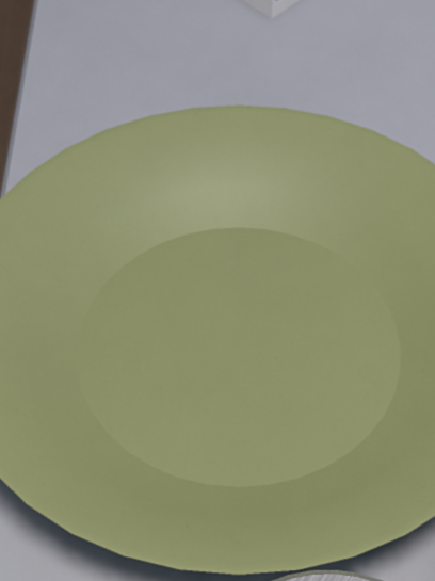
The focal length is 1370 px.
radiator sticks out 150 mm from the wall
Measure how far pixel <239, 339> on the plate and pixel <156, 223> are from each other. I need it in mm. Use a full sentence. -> Between pixel <239, 339> on the plate and pixel <156, 223>, the distance is 57 mm.
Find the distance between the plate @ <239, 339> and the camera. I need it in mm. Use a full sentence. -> Relative to the camera, the plate @ <239, 339> sits at a depth of 453 mm.
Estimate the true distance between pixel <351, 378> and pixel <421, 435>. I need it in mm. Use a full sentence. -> Going straight from pixel <351, 378> to pixel <421, 435> covers 34 mm.
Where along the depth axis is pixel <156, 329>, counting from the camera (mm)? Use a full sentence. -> The distance between the lens and pixel <156, 329> is 456 mm.
